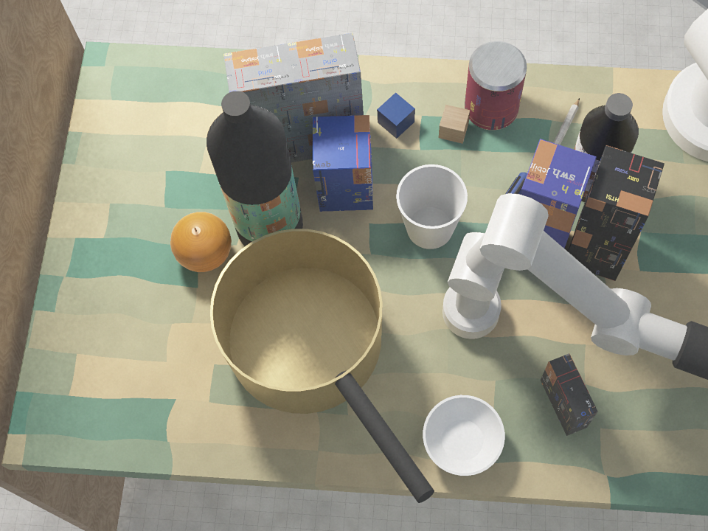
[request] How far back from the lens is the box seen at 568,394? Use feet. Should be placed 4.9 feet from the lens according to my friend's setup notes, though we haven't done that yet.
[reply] 4
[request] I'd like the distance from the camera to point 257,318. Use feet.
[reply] 4.5
